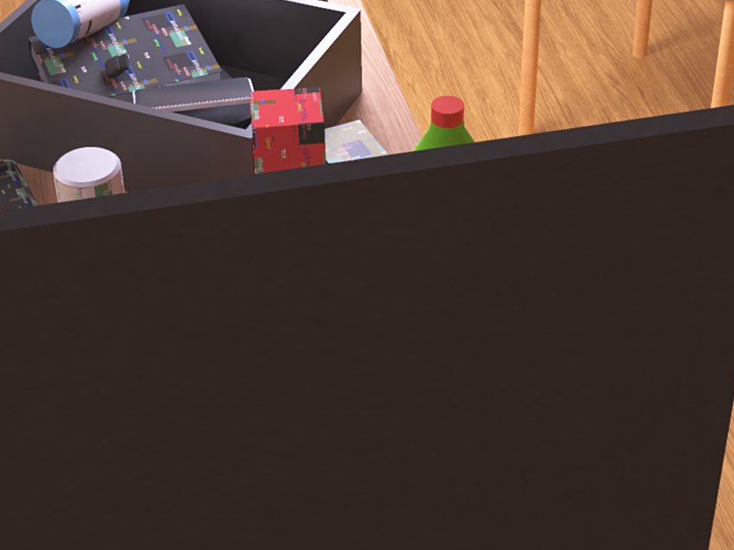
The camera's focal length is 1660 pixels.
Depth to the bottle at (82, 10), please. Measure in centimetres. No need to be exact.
199cm
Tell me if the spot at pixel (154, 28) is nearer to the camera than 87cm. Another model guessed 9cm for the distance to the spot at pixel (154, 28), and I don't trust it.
no
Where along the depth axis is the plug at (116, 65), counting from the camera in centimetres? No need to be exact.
198cm
